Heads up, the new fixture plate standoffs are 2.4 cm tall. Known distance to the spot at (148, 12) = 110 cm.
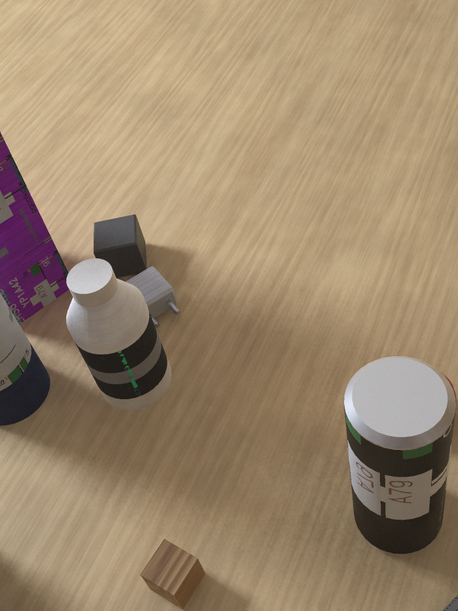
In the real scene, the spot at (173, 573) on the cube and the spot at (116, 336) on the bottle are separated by 17.9 cm, point to point.
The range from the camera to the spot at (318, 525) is 56.6 cm.
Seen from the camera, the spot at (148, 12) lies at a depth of 110 cm.
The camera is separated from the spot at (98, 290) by 56.4 cm.
